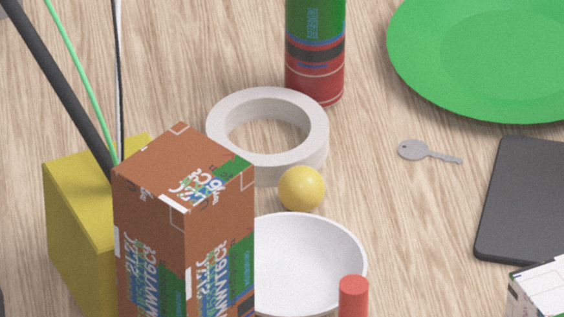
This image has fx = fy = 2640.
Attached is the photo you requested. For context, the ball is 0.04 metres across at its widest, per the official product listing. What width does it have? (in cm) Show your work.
True span ≈ 4.0 cm, as given
Answer: 4.0 cm
